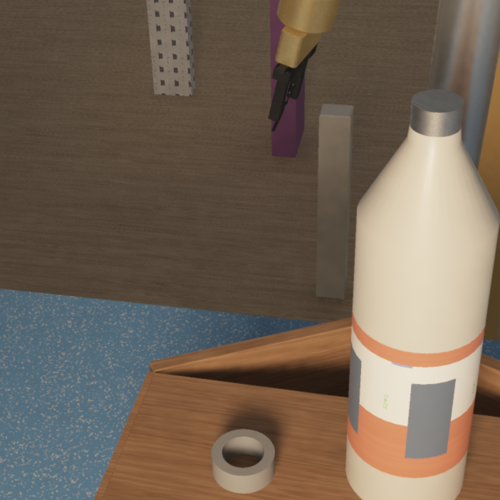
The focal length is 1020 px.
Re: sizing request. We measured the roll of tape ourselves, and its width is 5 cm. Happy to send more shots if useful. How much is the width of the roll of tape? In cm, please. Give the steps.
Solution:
Physical size ≈ 5.0 cm, as given
Answer: 5.0 cm
